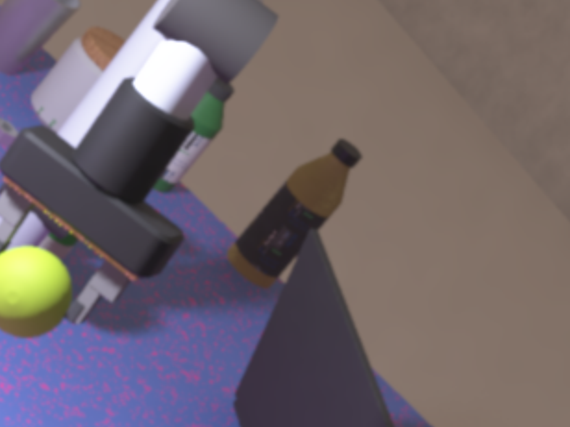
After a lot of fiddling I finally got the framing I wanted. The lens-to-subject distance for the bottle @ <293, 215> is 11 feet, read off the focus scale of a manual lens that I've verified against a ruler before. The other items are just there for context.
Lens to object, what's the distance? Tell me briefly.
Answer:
Based on your figure, 11 feet.
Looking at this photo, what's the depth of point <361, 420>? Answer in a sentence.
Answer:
The camera is 9.2 feet from point <361, 420>.
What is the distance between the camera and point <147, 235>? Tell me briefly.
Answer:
7.9 feet from the camera.
